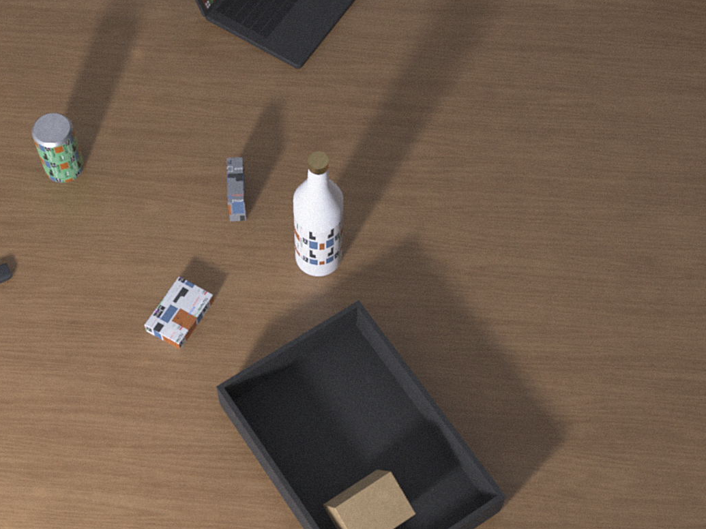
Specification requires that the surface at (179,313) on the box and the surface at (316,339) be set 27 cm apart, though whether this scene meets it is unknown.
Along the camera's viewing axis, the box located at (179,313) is 212 cm out.
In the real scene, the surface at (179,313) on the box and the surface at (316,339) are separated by 22 cm, point to point.
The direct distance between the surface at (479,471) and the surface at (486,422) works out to 13 cm.
